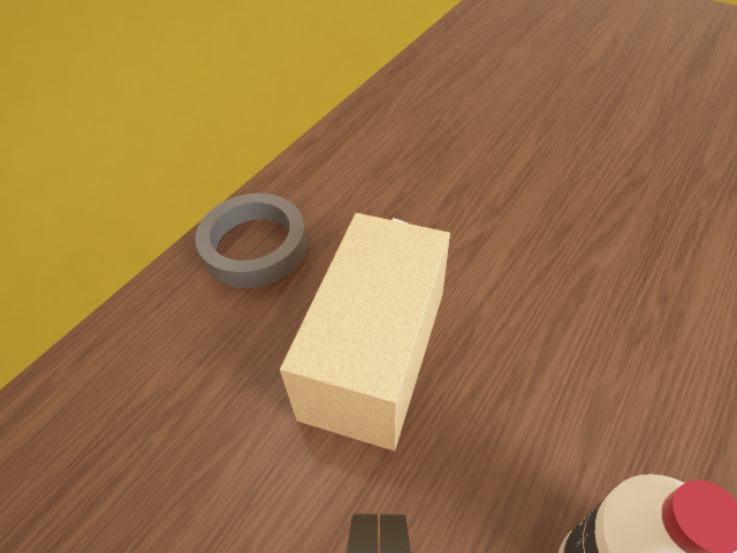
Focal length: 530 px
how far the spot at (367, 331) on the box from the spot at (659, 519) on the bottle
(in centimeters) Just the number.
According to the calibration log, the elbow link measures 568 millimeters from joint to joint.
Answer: 19.3
